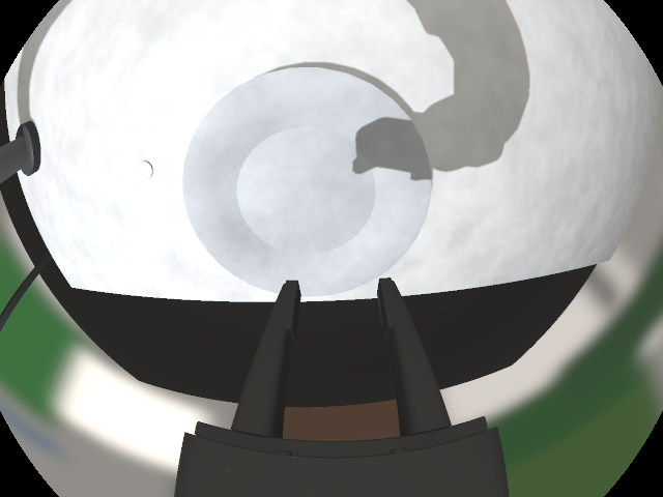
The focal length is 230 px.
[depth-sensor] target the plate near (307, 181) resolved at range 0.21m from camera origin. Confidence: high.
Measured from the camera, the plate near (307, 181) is 0.21m away.
